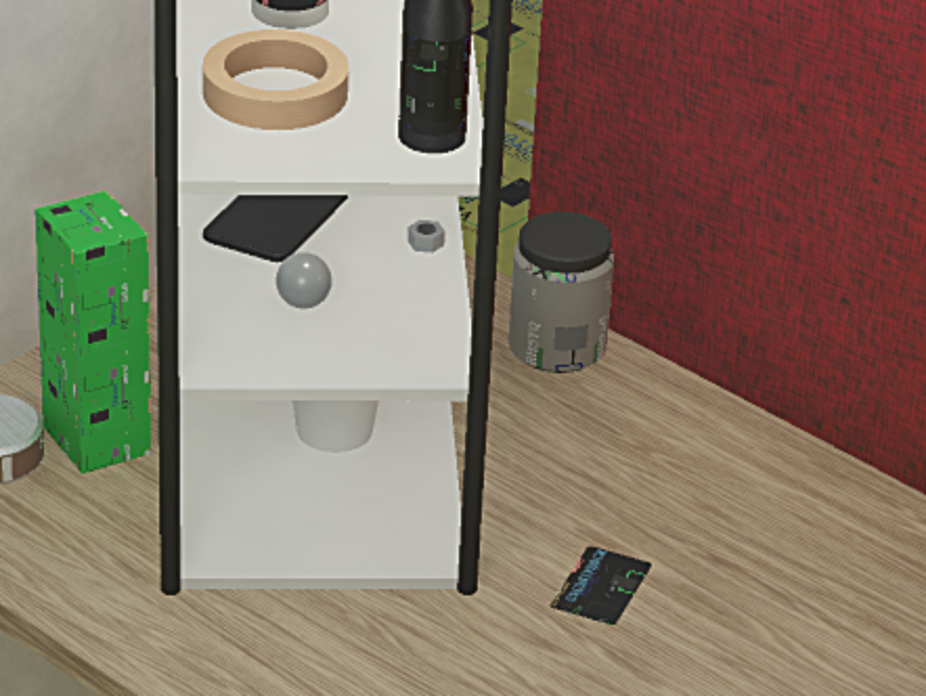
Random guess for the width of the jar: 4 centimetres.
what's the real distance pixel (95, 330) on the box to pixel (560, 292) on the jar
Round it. 40 centimetres
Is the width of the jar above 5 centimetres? Yes
